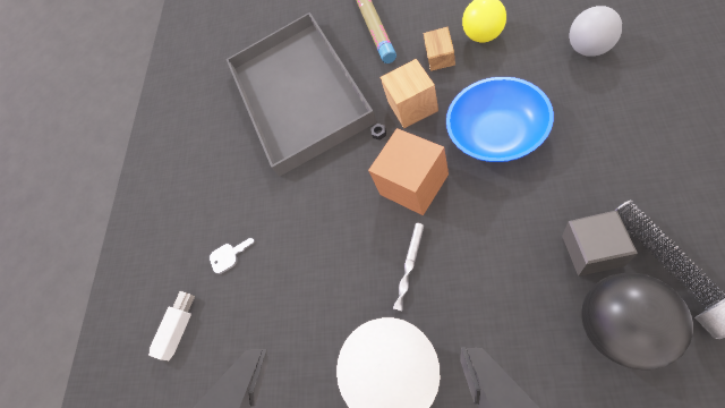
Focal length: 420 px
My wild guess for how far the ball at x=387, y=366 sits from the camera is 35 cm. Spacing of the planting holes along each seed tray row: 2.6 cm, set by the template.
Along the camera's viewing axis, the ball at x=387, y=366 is 24.7 cm out.
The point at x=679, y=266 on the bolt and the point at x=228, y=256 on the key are 34.2 cm apart.
